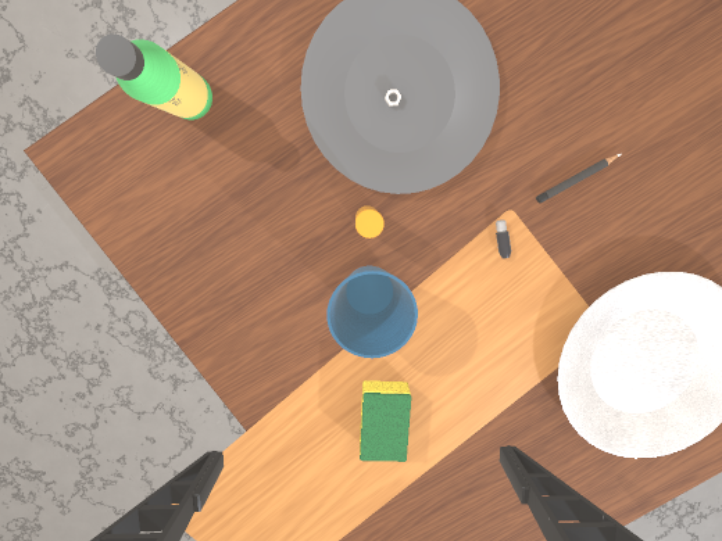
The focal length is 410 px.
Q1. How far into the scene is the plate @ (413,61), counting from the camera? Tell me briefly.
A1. Roughly 45.6 cm from the viewpoint.

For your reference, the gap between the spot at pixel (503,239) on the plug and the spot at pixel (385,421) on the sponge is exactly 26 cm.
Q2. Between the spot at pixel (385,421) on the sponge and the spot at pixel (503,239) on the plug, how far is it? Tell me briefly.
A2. I get 26 cm.

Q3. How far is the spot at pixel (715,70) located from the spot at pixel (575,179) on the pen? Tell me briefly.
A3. I get 20.1 cm.

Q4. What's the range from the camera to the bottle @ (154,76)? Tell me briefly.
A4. The depth is 35.4 cm.

